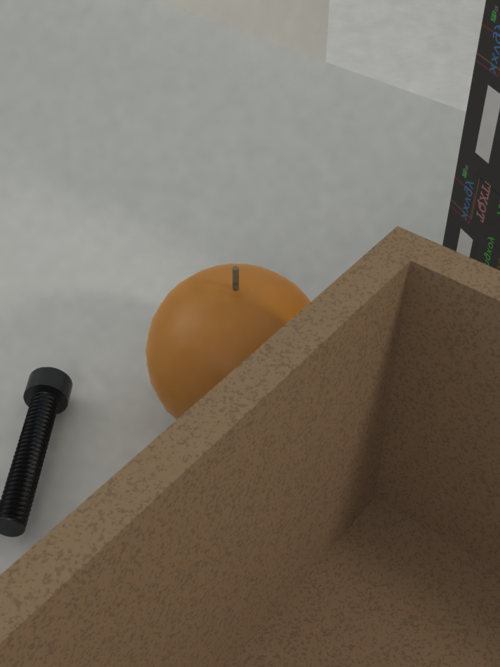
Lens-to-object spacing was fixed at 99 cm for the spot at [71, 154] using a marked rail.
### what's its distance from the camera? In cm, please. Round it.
99 cm.

